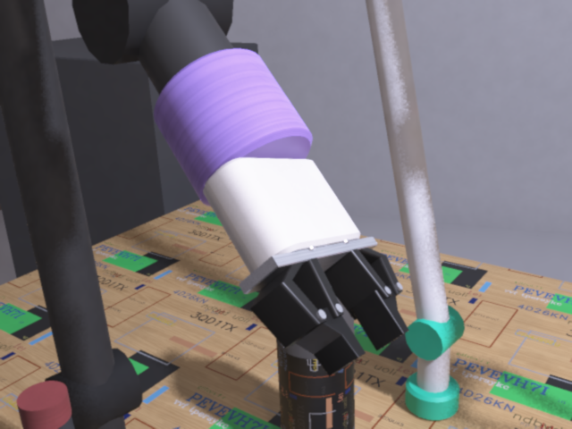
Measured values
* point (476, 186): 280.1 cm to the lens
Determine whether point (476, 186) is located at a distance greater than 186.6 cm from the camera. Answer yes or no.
yes

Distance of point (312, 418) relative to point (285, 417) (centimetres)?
Straight line: 3.2 cm.

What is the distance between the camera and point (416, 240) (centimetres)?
The camera is 60.8 cm from point (416, 240).

